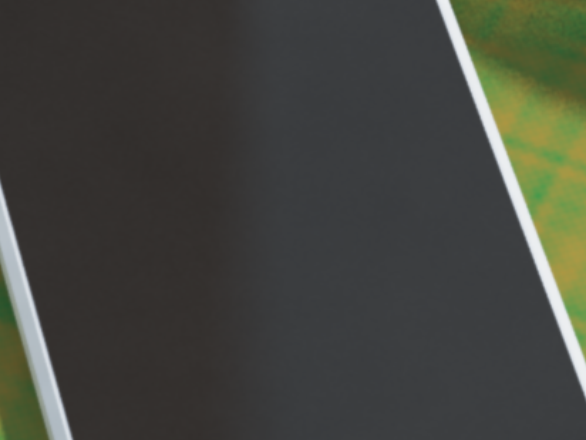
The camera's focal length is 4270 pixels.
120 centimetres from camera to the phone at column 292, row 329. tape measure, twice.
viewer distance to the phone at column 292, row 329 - 120 centimetres
